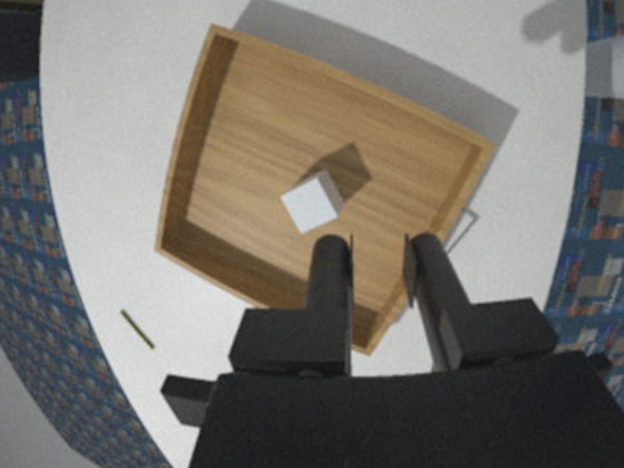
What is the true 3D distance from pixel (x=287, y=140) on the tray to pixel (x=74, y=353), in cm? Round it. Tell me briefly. Measured point to point, pixel (x=287, y=140) on the tray and pixel (x=74, y=353) are 277cm apart.
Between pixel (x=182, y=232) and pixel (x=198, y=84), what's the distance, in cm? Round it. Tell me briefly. Going straight from pixel (x=182, y=232) to pixel (x=198, y=84) covers 14cm.
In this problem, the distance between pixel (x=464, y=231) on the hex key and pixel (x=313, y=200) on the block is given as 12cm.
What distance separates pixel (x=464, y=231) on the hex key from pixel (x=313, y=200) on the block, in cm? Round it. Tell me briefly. Going straight from pixel (x=464, y=231) on the hex key to pixel (x=313, y=200) on the block covers 12cm.
